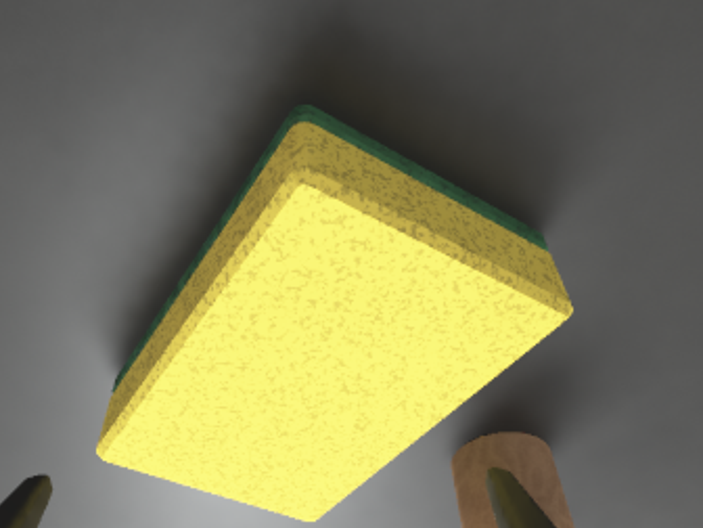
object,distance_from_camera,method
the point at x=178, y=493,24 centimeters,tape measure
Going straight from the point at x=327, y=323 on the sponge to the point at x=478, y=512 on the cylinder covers 9.8 centimeters.
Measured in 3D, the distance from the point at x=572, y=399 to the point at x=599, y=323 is 3.4 centimeters.
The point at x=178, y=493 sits 24 centimeters from the camera.
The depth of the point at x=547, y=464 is 21.6 centimeters.
